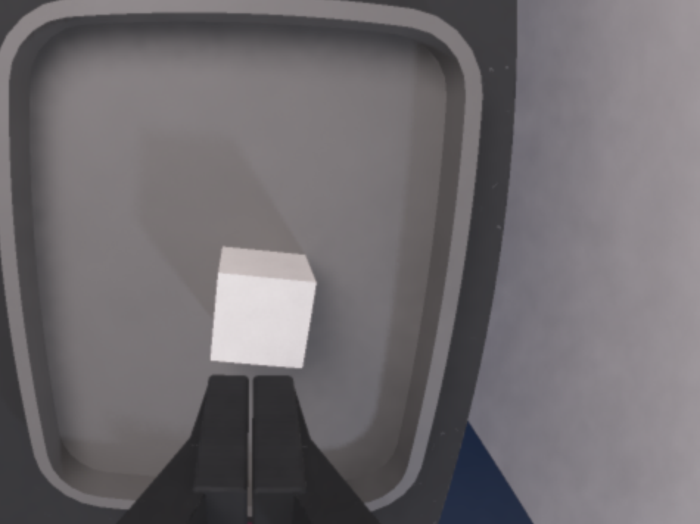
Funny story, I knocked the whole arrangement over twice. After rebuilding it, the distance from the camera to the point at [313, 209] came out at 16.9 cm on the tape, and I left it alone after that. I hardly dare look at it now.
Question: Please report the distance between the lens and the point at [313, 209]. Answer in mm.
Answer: 169 millimetres.

